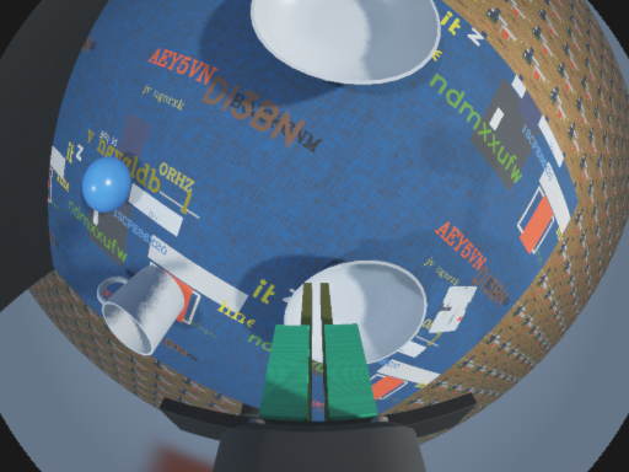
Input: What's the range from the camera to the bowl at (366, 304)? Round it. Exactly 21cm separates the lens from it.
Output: 21cm
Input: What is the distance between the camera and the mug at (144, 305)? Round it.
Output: Roughly 16cm
